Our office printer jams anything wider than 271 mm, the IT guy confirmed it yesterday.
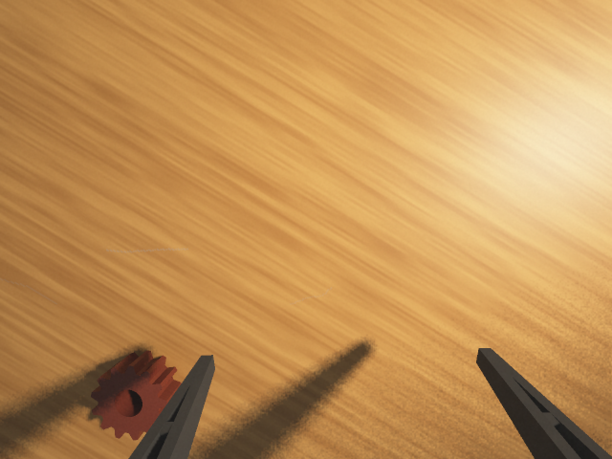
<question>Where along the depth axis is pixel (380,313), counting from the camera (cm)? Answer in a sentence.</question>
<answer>In camera coordinates, pixel (380,313) has a depth of 13.5 cm.</answer>
